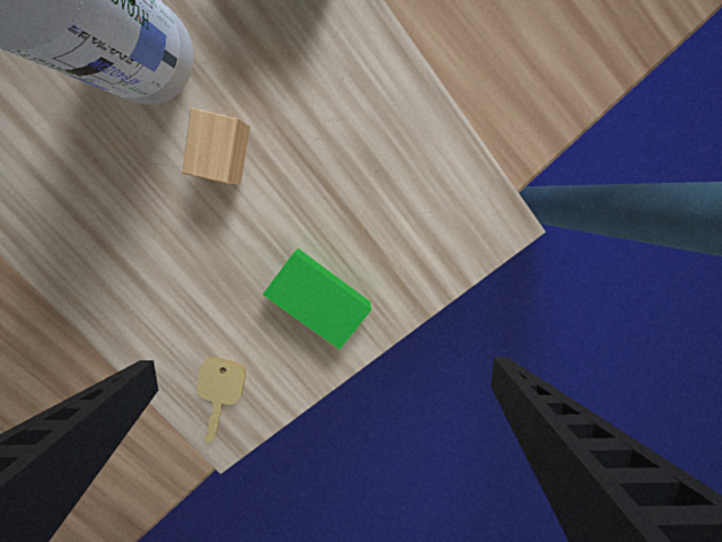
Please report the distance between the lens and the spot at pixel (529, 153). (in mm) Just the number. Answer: 203
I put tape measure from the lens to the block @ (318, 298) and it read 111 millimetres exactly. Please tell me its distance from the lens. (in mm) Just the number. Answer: 111
